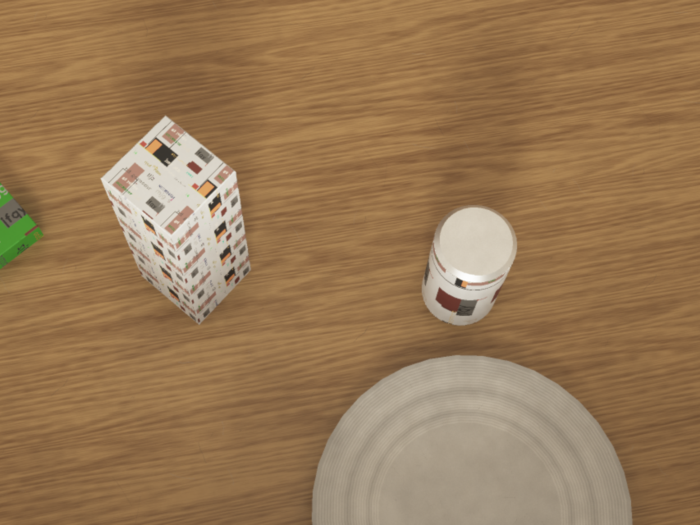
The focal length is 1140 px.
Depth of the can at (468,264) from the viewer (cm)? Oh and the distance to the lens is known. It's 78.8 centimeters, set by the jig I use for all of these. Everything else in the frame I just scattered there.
78.8 centimeters
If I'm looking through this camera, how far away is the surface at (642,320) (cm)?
89 centimeters
